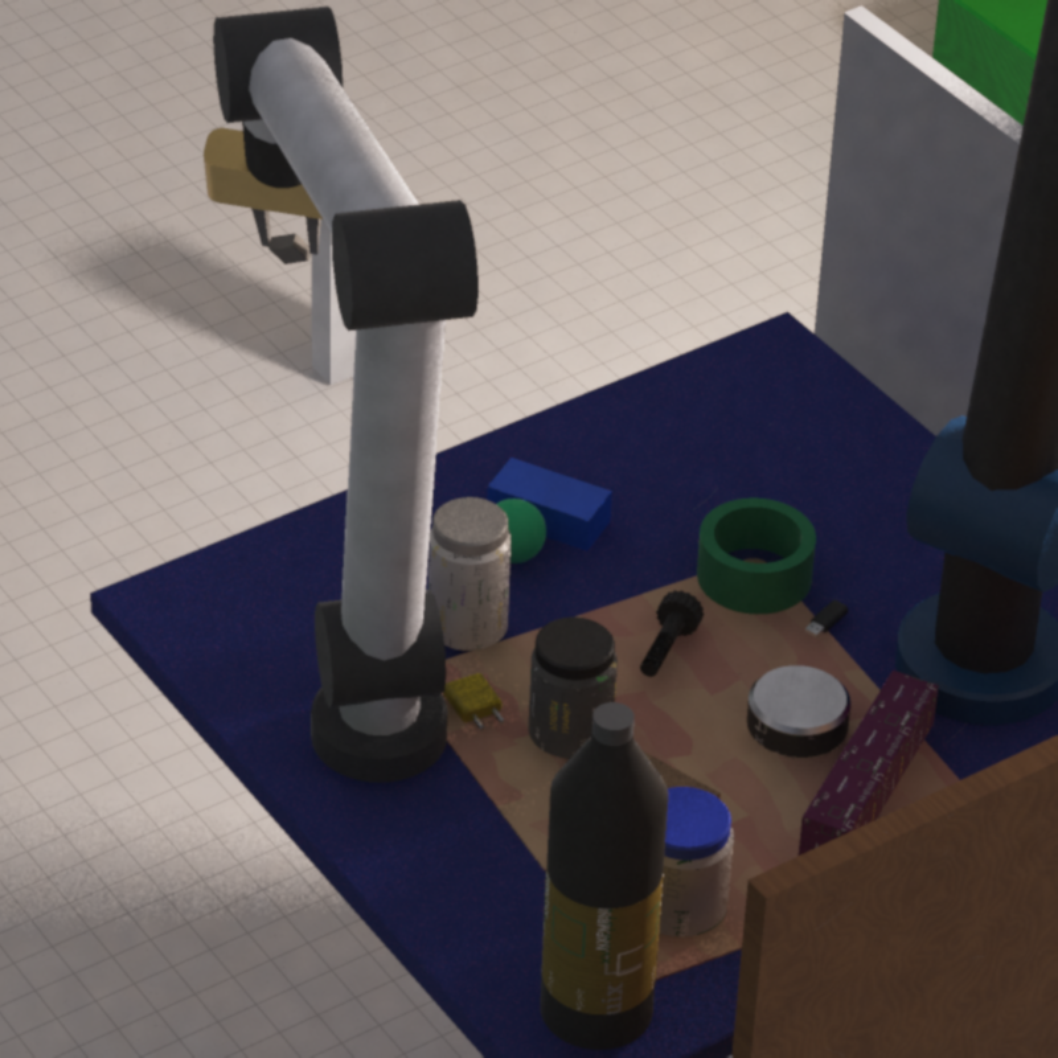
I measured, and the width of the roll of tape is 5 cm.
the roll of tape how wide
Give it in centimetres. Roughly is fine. 5 cm
